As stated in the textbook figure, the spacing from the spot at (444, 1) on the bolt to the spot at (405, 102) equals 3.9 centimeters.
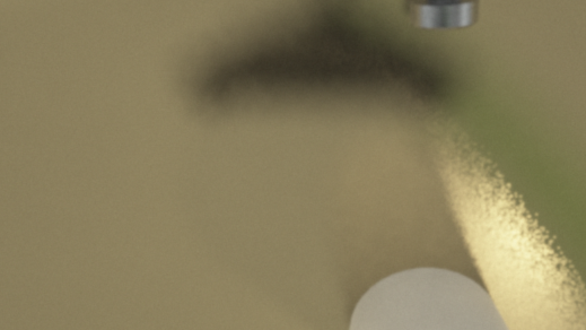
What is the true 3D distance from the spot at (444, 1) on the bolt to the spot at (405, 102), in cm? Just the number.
3.9
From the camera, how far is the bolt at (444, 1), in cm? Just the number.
17.8
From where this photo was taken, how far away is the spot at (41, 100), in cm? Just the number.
21.6
